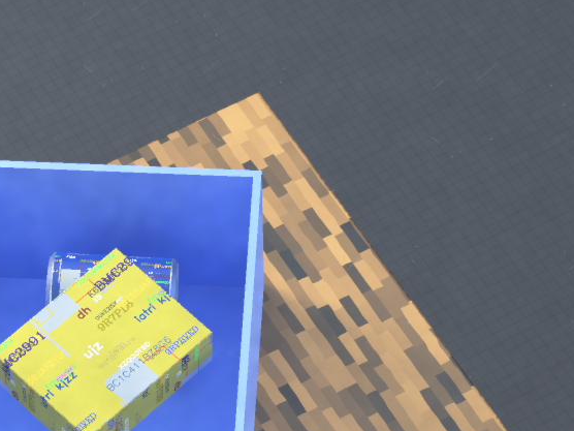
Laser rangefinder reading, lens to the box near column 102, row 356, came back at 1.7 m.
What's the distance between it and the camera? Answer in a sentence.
You said it's 1.7 m.
